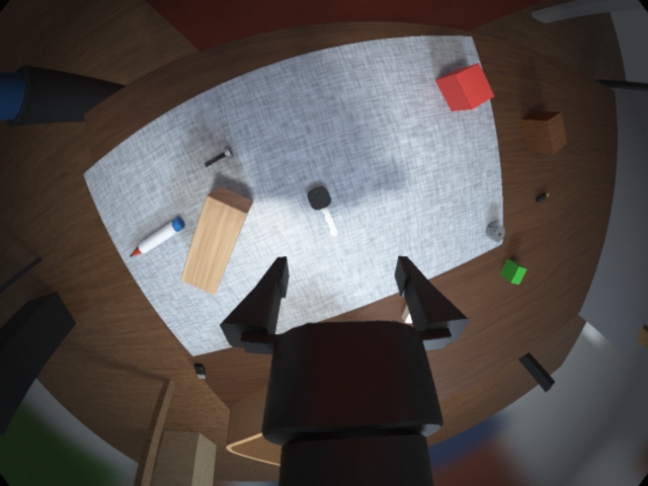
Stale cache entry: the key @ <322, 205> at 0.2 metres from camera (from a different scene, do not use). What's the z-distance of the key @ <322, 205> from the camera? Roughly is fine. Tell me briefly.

Estimated at 0.24 metres.

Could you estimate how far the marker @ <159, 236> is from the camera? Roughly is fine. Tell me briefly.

I'd estimate 0.22 metres.

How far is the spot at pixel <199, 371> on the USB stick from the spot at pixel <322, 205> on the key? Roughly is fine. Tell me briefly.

About 0.31 metres.

